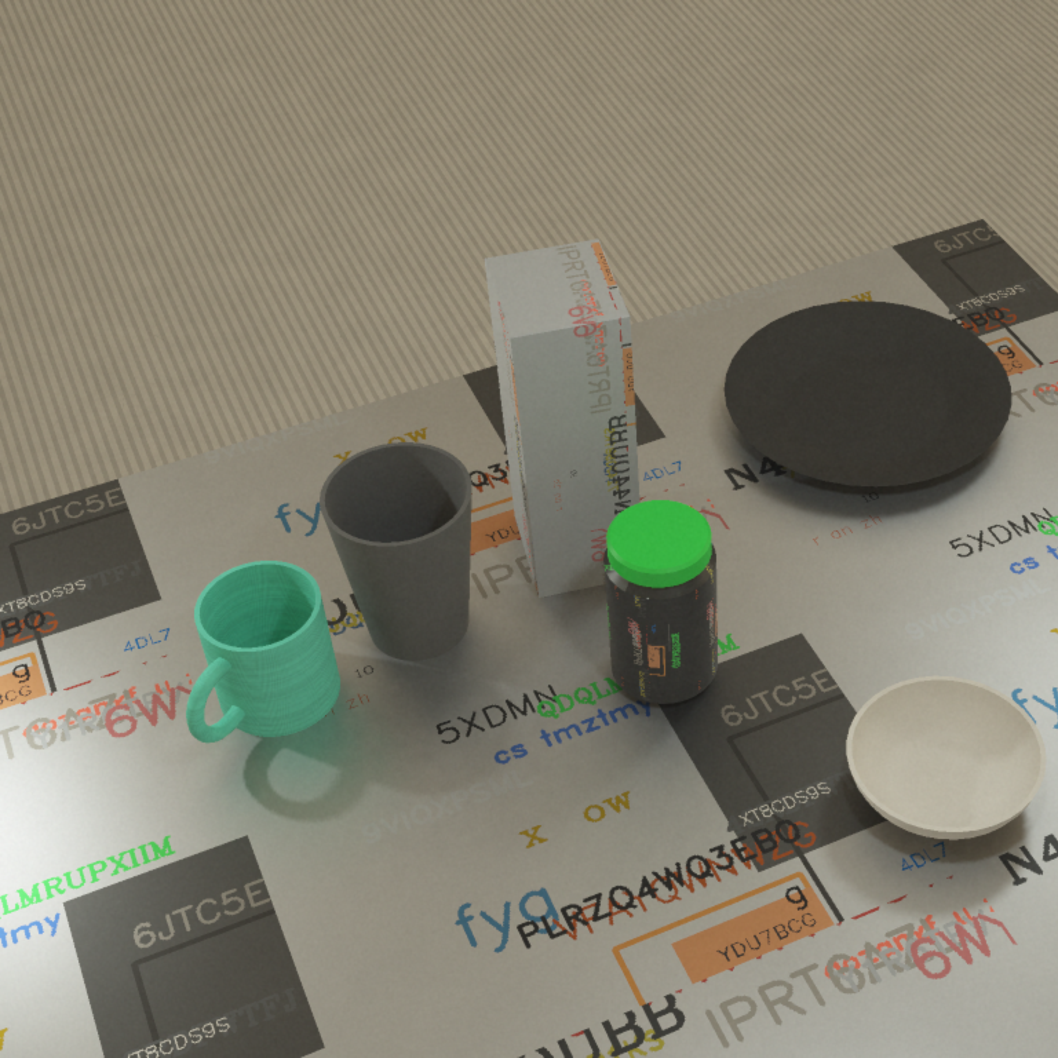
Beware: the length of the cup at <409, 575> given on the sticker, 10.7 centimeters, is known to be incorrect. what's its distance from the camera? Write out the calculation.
Real span ≈ 13.2 cm
Edge pixels: (396, 442), (396, 657)
Span in pixels = 657 - 442 = 215 px
Focal length ≈ 1870 px
Distance = focal length · real span / span in pixels = 1870 · 13.2 / 215 = 114.8 cm
